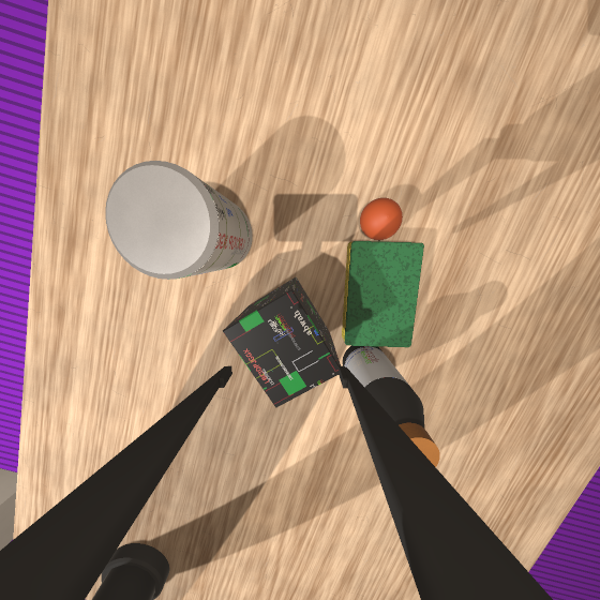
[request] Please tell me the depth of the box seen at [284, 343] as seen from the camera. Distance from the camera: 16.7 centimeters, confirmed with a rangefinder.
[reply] Using the given value, 16.7 centimeters.
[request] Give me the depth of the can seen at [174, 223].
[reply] The depth is 13.8 centimeters.
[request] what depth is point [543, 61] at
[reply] That's 20.5 centimeters.
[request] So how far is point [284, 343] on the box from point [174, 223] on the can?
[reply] It comes to 10.4 centimeters.
